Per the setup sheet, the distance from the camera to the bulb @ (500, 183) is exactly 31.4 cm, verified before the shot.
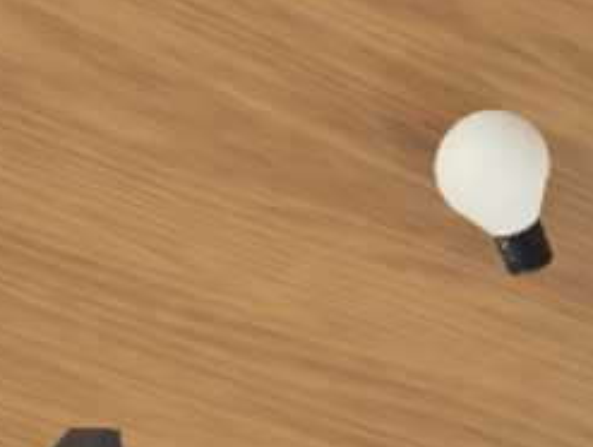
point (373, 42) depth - 34.7 cm
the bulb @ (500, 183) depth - 31.4 cm
